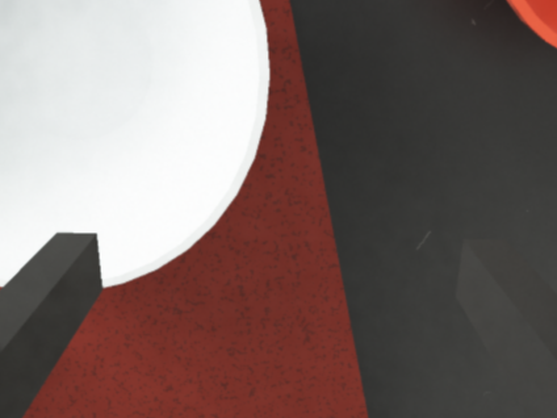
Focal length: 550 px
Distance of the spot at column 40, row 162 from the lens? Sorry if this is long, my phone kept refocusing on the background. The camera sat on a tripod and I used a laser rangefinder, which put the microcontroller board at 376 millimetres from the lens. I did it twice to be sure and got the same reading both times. 206 millimetres
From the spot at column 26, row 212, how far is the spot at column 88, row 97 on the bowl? 48 millimetres
